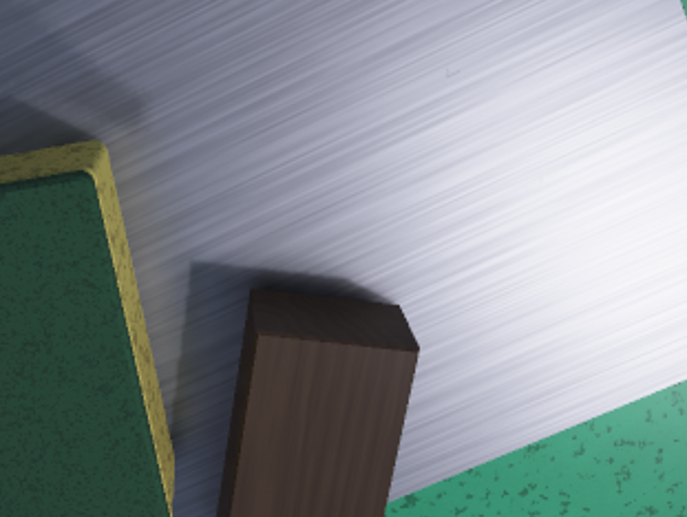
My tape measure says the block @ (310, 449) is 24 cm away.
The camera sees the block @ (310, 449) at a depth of 24 cm.
